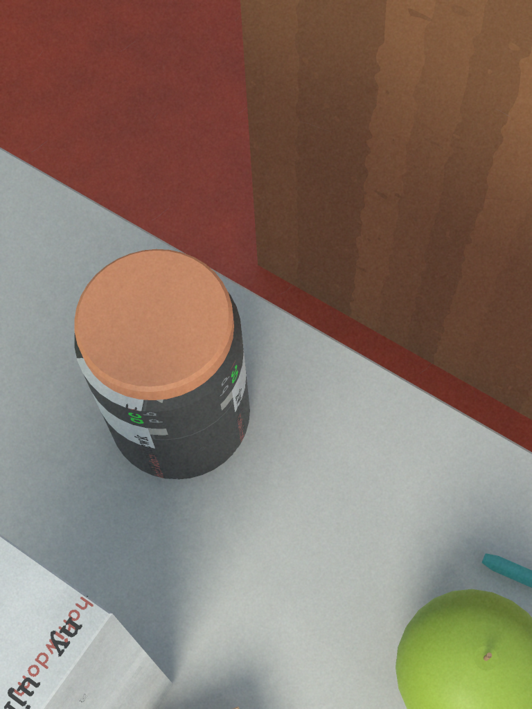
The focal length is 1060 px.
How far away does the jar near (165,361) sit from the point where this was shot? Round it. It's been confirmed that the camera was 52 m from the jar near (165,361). About 52 centimetres, going by the photo. Is 52 m a typo?
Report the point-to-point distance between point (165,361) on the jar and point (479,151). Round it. Around 62 centimetres
